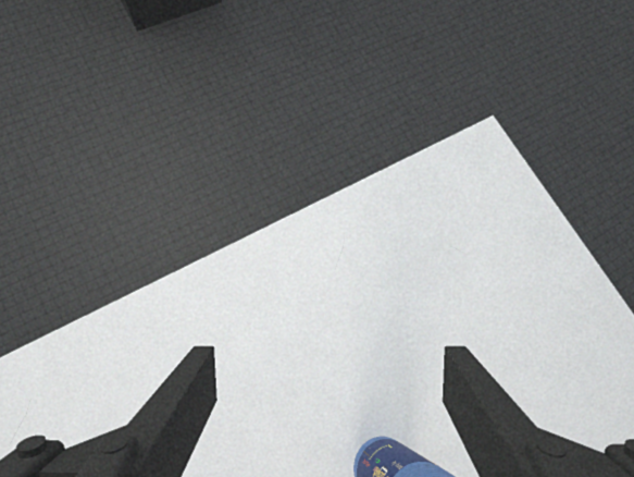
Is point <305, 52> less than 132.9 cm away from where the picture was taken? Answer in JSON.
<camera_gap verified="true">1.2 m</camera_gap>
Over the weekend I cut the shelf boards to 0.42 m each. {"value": true}
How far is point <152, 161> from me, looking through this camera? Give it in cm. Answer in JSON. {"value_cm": 105.8}
